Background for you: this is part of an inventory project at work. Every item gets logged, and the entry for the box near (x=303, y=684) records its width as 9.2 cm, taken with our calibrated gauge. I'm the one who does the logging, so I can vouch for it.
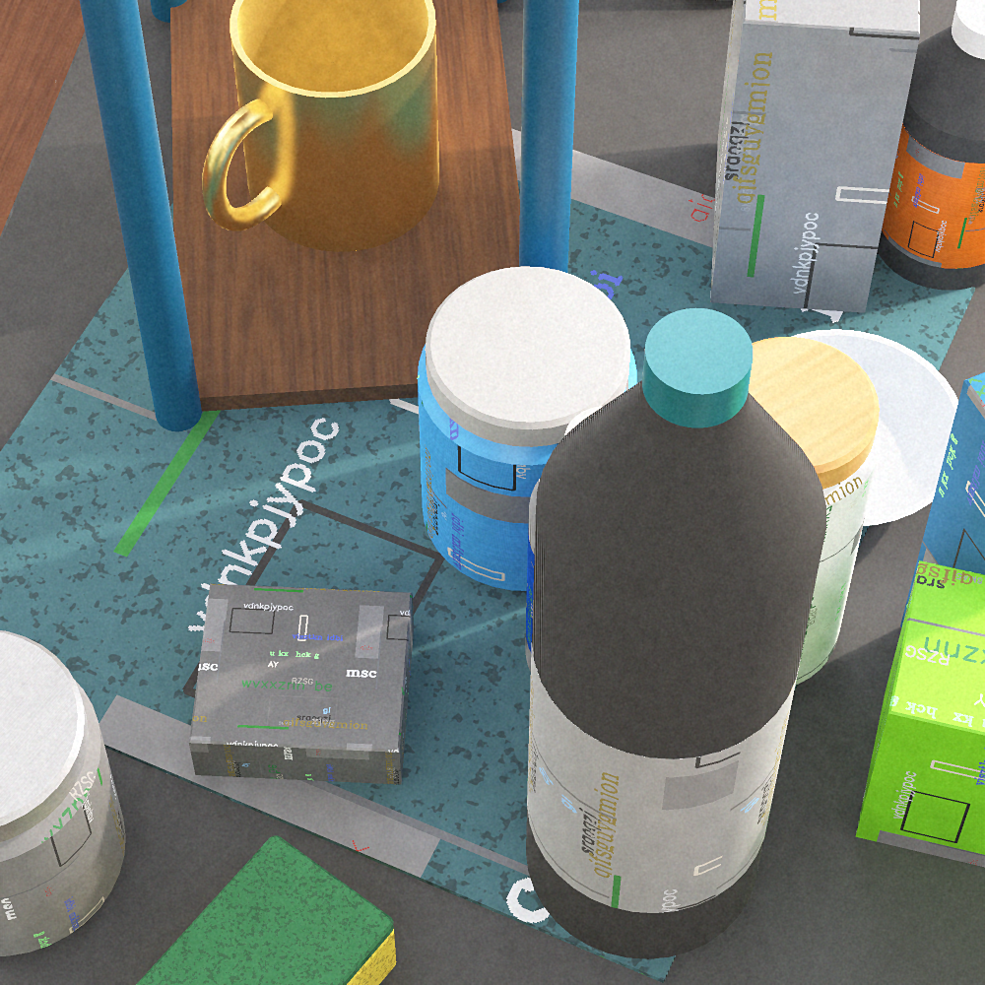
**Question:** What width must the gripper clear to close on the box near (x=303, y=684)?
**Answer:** 9.2 cm

